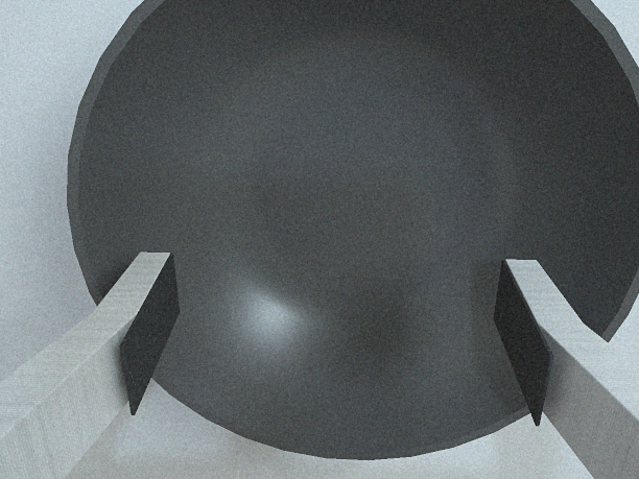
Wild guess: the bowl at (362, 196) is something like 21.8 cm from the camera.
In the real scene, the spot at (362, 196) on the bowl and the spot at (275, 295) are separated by 4.6 cm, point to point.
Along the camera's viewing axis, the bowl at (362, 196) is 19.8 cm out.
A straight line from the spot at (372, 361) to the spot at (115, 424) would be 11.3 cm long.
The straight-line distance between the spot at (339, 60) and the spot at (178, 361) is 10.3 cm.
